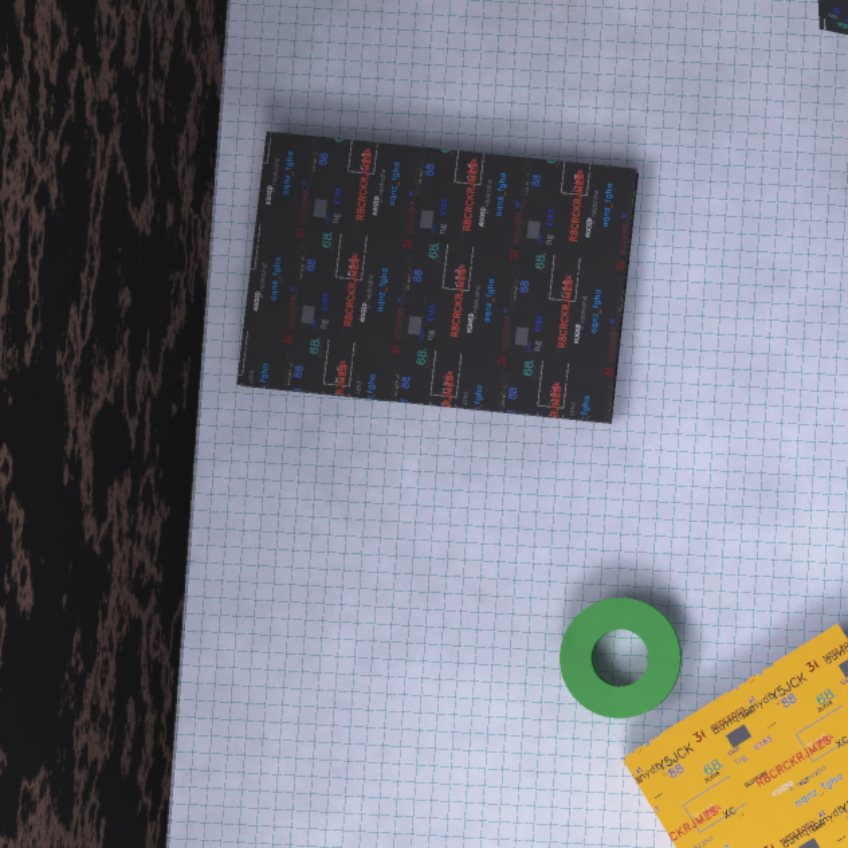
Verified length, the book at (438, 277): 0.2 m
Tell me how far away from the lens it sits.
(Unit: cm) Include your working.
Real span ≈ 20.0 cm (given)
Opposite edges: (250, 258), (624, 296)
Span in pixels = √((624 - 250)² + (296 - 258)²) = 376 px
Focal length ≈ 3270 px
Distance = focal length · real span / span in pixels = 3270 · 20.0 / 376 = 173.9 cm
